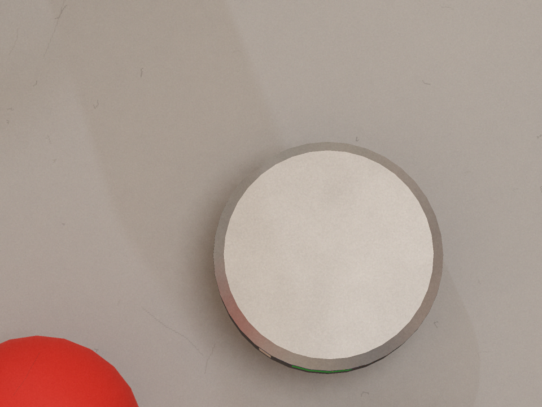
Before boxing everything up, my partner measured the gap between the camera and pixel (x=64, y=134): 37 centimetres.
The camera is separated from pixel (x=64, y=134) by 37 centimetres.
